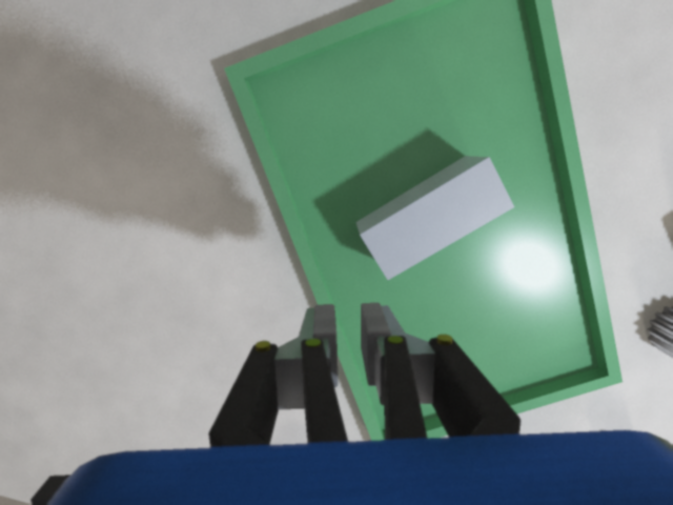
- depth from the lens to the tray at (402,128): 21 cm
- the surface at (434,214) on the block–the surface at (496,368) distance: 12 cm
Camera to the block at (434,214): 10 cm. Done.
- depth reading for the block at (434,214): 10 cm
